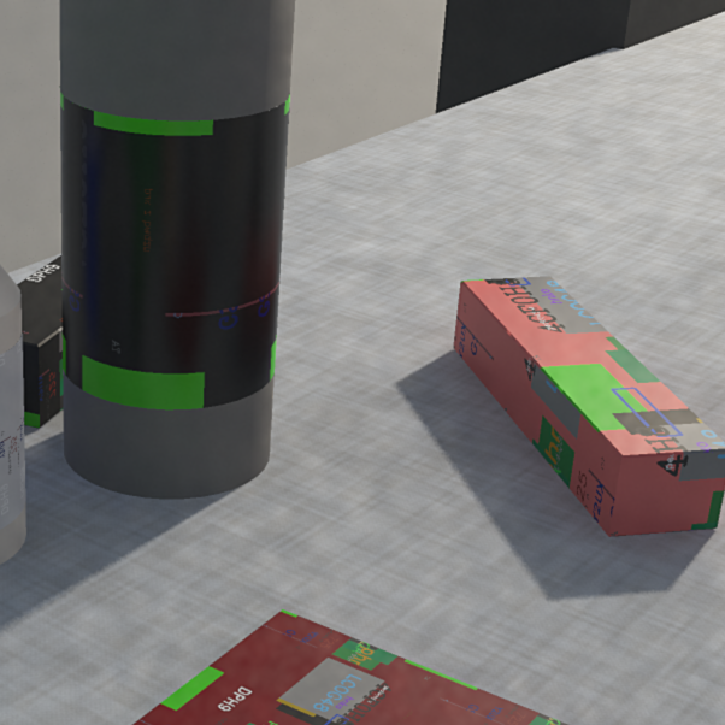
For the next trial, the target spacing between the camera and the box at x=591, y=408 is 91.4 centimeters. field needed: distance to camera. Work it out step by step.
True size ~ 5.9 cm
Opposite edges: (540, 455), (633, 357)
Size in pixels = sqrt((633 - 540)**2 + (455 - 357)**2) = 135 px
Focal length ~ 1670 px
Depth = focal length * true size / size in pixels = 1670 * 5.9 / 135 = 73.0 cm
